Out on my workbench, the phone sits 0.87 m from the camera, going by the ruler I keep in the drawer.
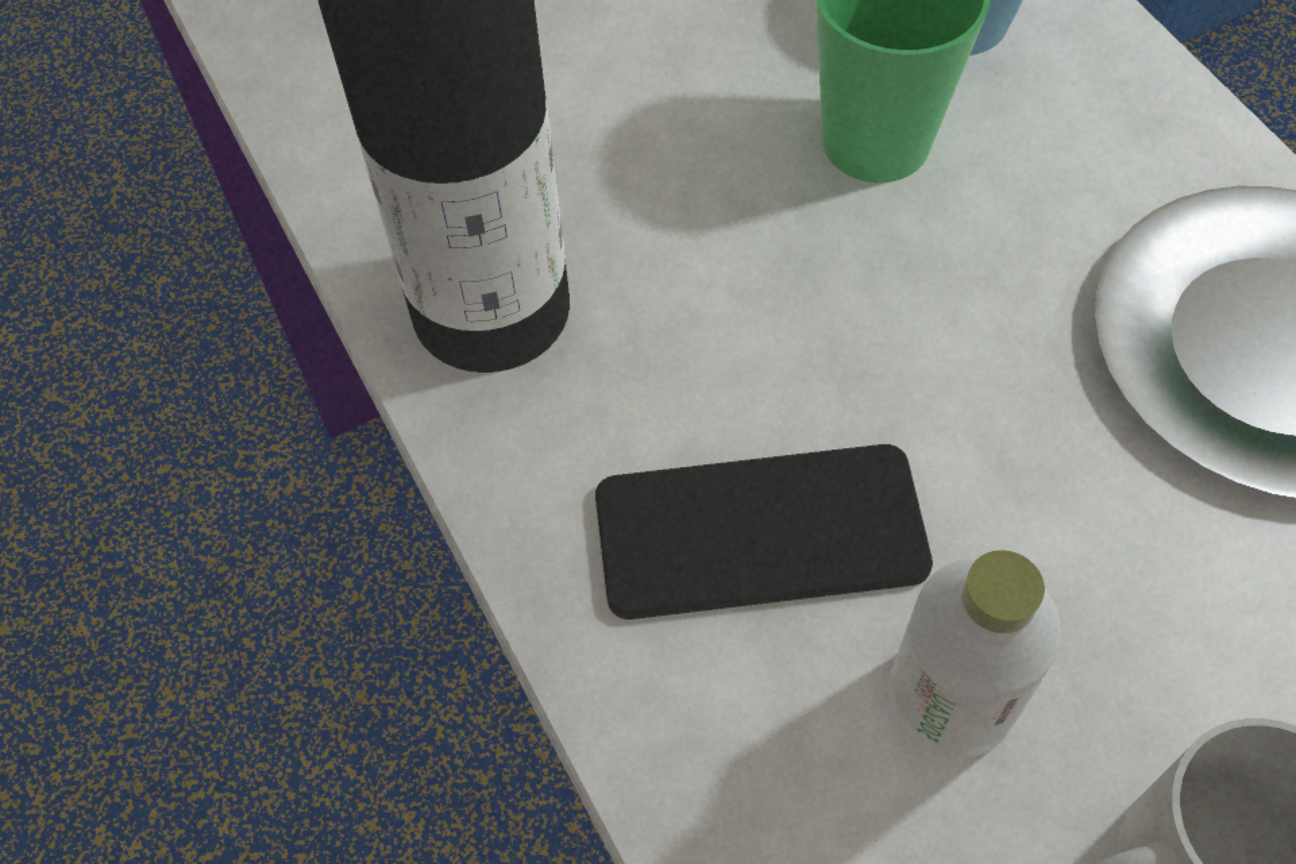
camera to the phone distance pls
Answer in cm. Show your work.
Distance from the camera = 87.0 cm (given)
There's nothing to calculate: the depth is 87.0 cm.
